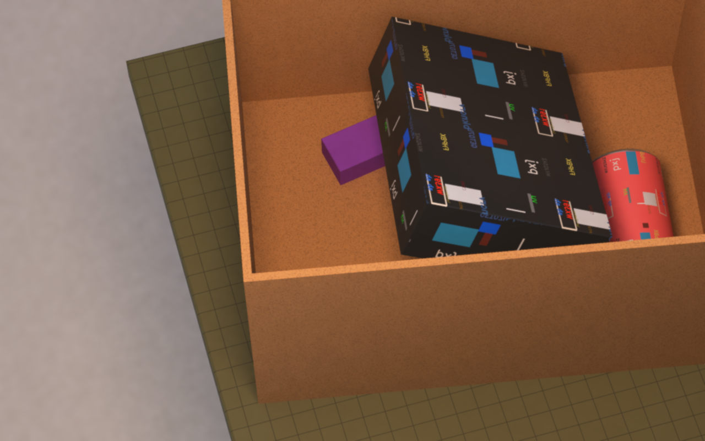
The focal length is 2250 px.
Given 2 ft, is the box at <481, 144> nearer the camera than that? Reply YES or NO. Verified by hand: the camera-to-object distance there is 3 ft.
NO.
